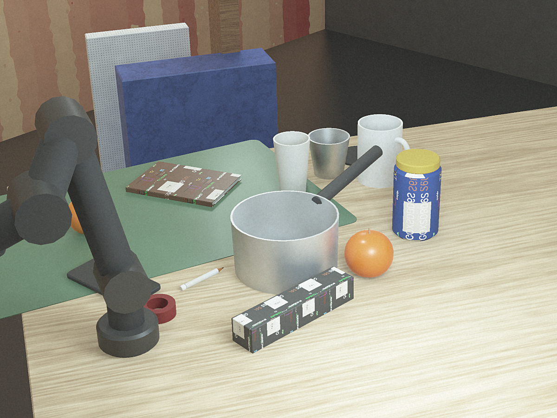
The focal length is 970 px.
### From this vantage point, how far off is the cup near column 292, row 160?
1.73 metres.

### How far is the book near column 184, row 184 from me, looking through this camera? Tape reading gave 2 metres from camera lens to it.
2 metres from the camera.

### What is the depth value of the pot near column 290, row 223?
Depth: 1.77 metres.

